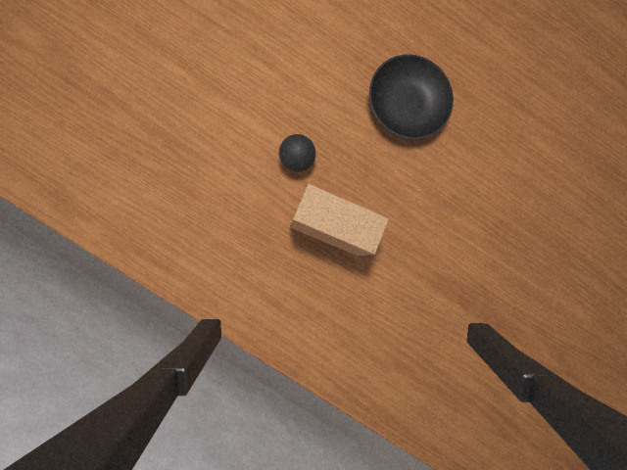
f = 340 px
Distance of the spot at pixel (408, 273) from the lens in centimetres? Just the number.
52.3
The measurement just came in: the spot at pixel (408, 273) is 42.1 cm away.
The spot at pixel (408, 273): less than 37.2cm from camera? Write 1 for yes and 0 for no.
0
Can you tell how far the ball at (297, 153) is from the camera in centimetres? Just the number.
37.4
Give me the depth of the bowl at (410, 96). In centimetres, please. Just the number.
43.6
